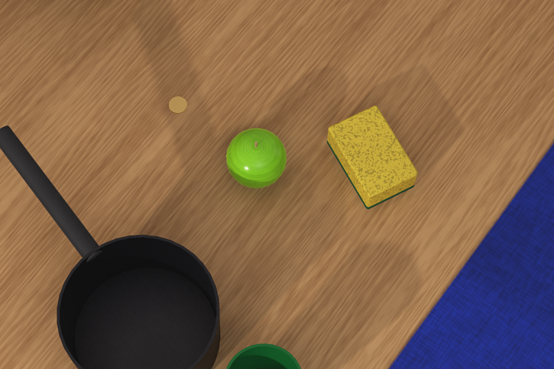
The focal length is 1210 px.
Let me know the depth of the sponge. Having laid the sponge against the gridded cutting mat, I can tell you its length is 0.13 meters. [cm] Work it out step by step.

Real span ~ 13.0 cm (your figure)
Endpoints: (348, 117), (395, 195)
Span in pixels = sqrt((395 - 348)**2 + (195 - 117)**2) = 91 px
Distance = focal length * real span / span in pixels = 1210 * 13.0 / 91 = 172.9 cm
